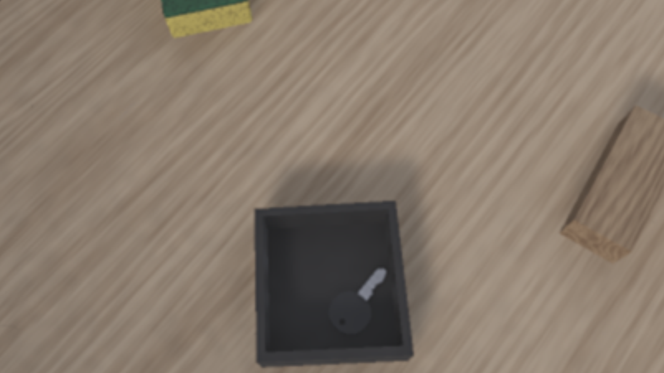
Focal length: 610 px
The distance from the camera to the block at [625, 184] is 40.4 cm.
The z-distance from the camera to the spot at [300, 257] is 41.3 cm.
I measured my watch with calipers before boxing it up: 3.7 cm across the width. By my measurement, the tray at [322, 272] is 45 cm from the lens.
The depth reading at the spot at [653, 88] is 50.8 cm.
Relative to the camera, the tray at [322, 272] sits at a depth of 45 cm.
